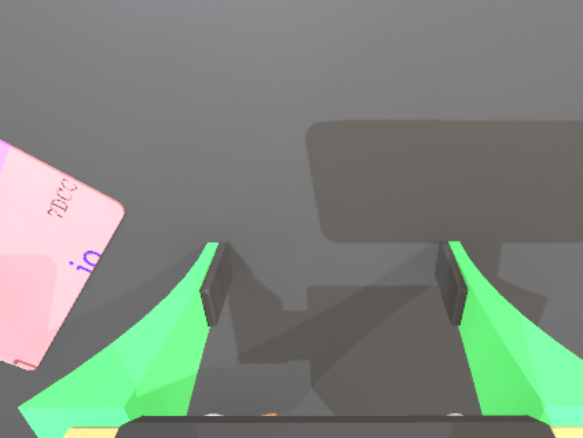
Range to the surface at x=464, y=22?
8 cm

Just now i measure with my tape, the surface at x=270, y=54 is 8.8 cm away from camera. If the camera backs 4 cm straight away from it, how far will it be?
12.8 cm

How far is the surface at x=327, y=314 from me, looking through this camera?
13.2 cm

